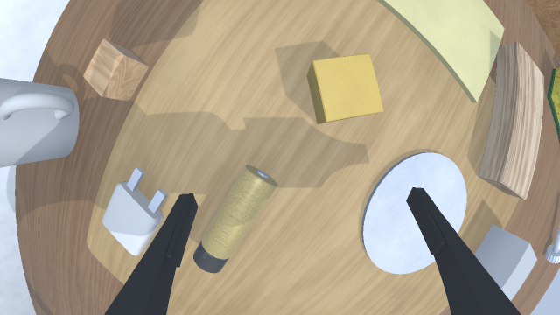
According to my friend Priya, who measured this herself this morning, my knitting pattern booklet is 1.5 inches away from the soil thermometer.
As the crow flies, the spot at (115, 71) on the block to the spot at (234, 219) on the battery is 4.4 inches.
